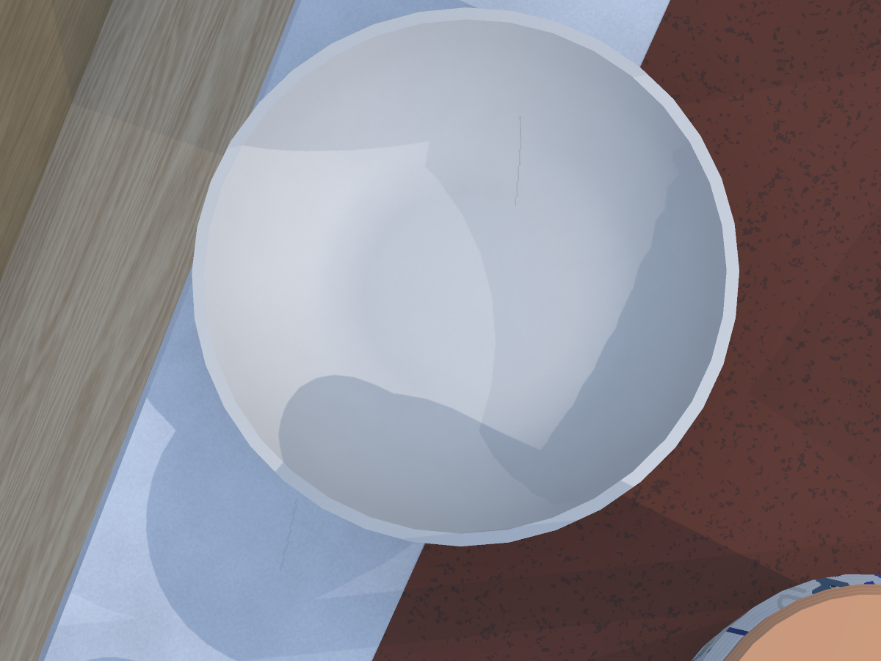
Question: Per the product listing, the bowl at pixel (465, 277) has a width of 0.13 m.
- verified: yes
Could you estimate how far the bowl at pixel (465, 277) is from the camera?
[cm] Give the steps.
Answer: Actual size ≈ 13.0 cm (from the question)
Edges: (273, 469), (657, 84)
Apparent size = √((657 - 273)² + (469 - 84)²) = 544 px
Focal length ≈ 2260 px
Distance from the camera = focal length · actual size / apparent size = 2260 · 13.0 / 544 = 54.0 cm
